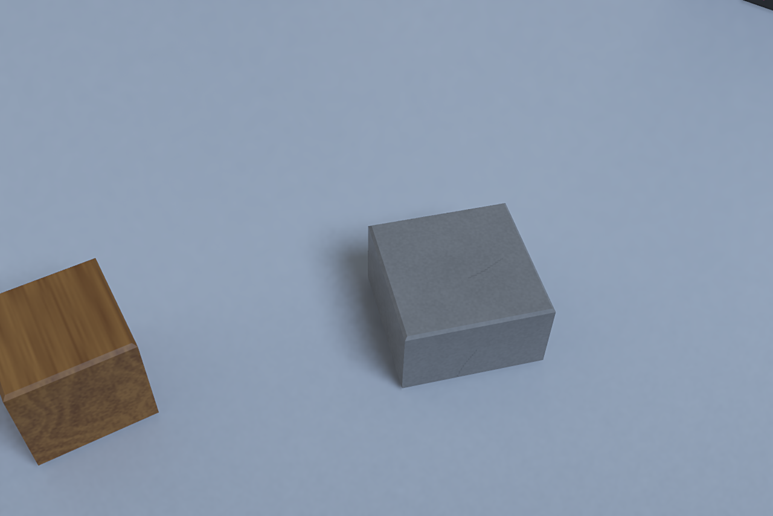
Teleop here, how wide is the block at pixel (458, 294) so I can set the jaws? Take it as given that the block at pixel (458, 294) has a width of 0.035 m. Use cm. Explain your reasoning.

Physical size ≈ 3.5 cm, as given
So the width is 3.5 cm.
